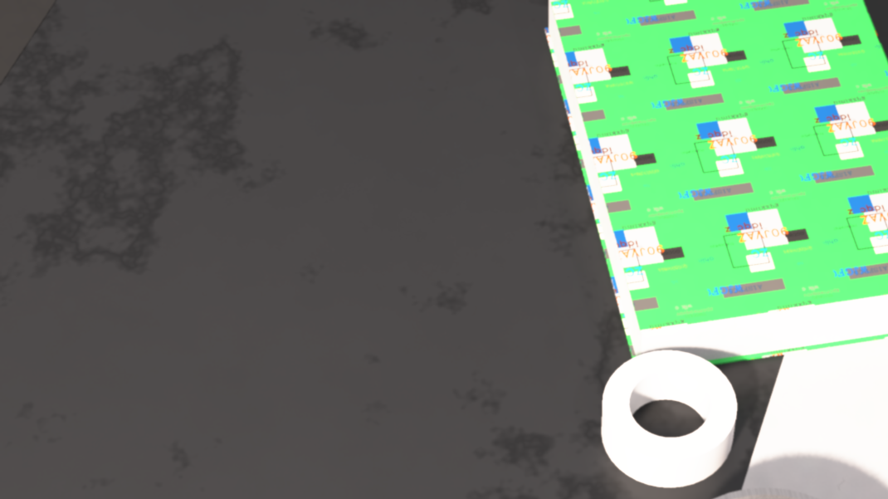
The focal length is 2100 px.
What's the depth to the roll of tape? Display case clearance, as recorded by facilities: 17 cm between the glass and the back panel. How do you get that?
Real span: about 5.1 cm
Edges: (602, 413), (734, 424)
Span in the image = sqrt((734 - 602)^2 + (424 - 413)^2) = 132 px
Depth = focal length * real span / span in the image = 2100 * 5.1 / 132 = 81.1 cm
